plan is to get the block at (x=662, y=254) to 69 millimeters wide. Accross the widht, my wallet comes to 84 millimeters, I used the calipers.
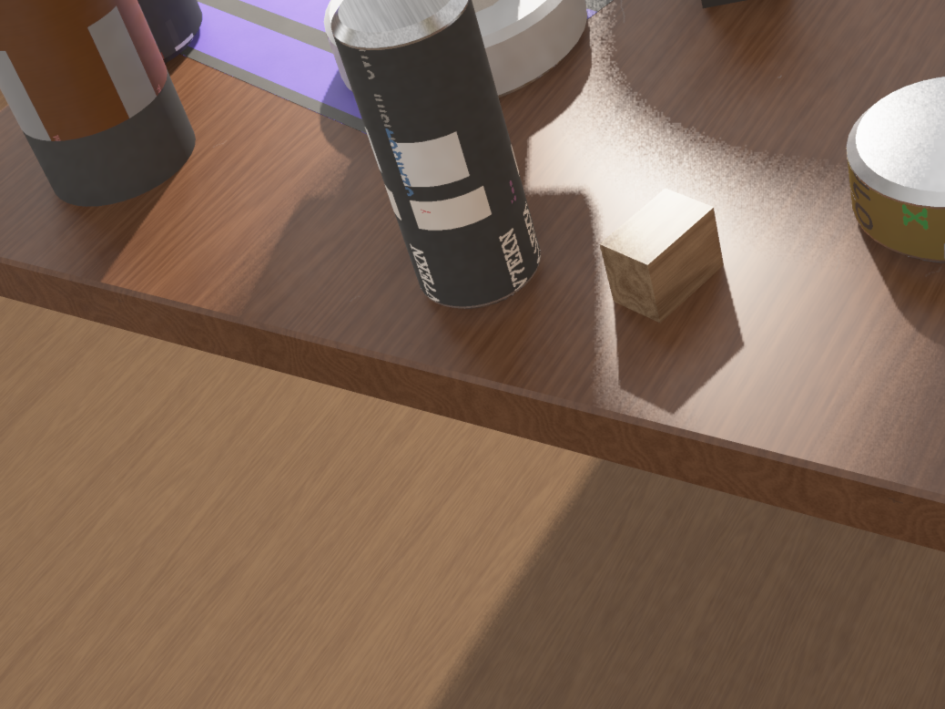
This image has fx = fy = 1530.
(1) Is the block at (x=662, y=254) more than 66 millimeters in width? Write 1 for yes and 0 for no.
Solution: 0
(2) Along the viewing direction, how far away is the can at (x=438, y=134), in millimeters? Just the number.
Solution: 572
